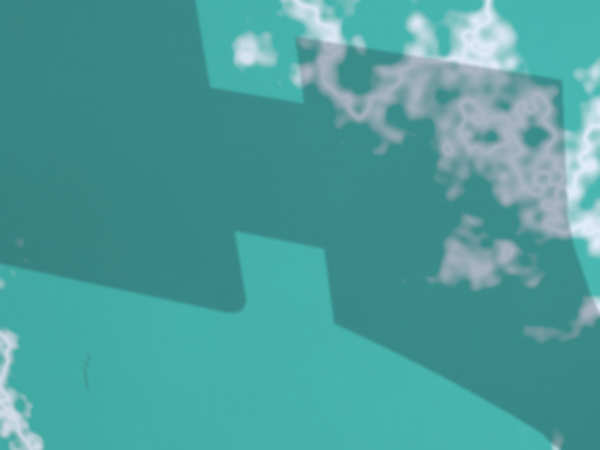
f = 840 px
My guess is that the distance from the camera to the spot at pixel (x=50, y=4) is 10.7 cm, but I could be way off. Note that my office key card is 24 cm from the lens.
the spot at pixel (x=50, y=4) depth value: 12.5 cm
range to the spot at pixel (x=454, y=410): 12 cm
